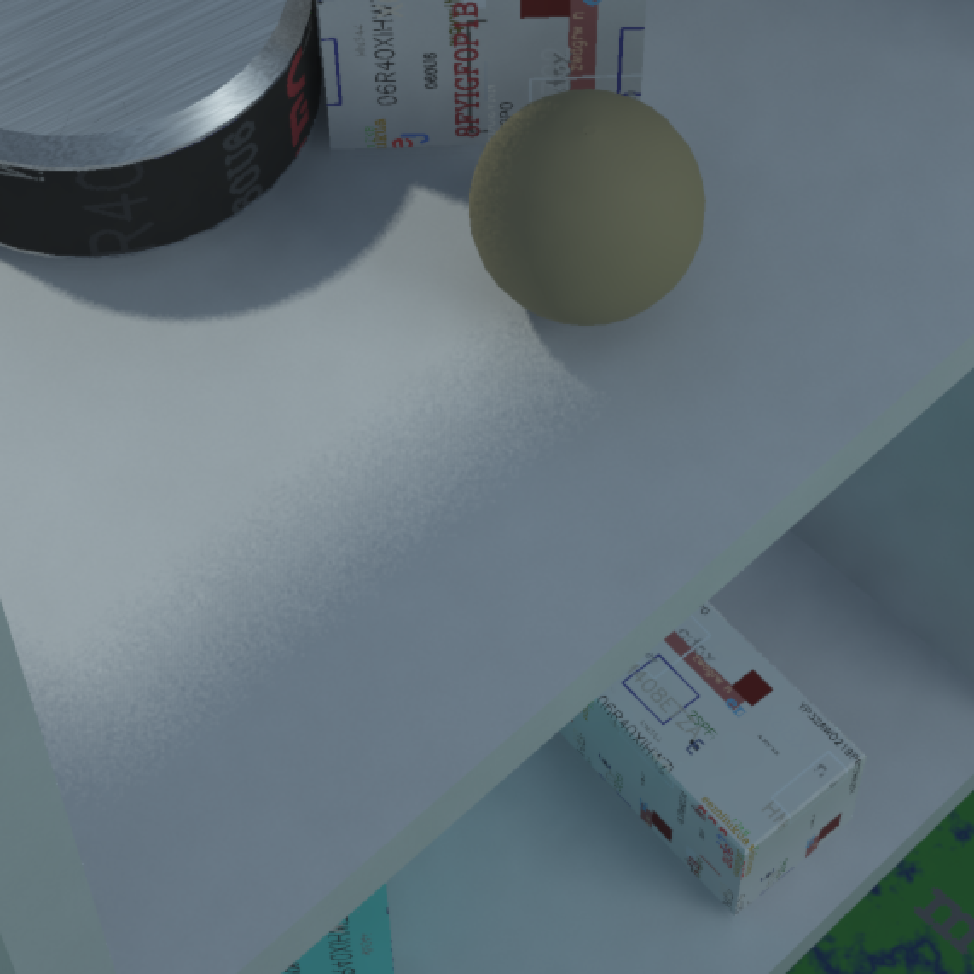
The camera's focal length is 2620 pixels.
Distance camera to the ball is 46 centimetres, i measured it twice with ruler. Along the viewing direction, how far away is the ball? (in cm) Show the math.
Distance ≈ 46.0 cm (your figure)
There's nothing to calculate: the depth is 46.0 cm.
